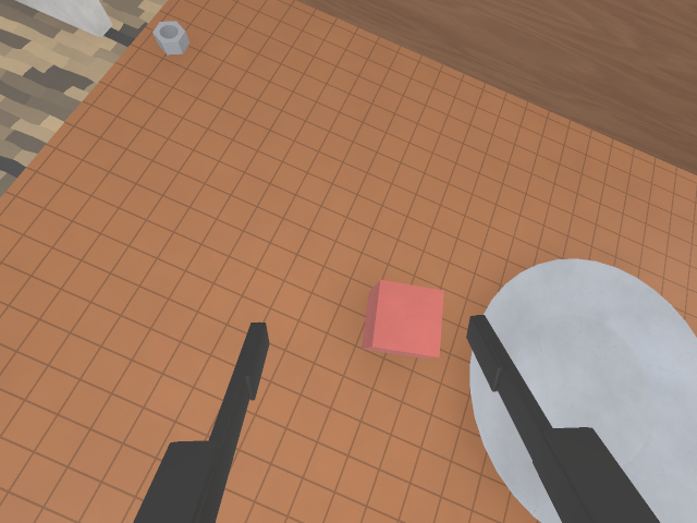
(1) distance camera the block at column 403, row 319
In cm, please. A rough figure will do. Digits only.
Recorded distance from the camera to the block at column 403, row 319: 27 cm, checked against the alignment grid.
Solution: 27
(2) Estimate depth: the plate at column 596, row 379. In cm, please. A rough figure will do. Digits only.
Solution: 33
